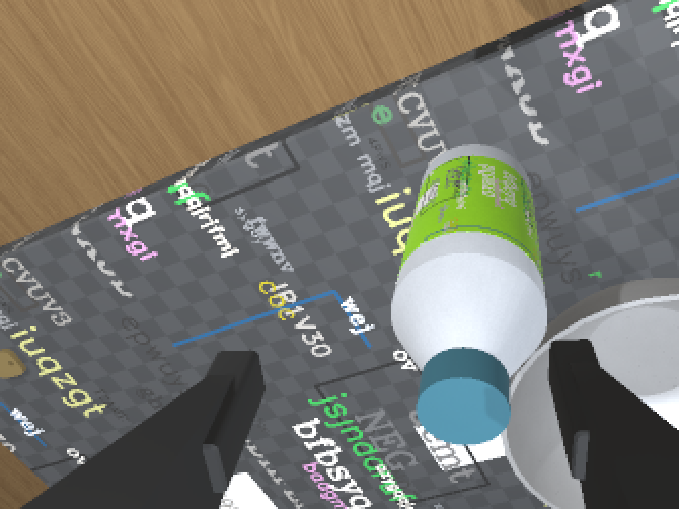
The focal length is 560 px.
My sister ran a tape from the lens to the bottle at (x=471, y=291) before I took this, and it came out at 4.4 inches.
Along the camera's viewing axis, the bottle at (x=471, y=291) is 4.4 inches out.
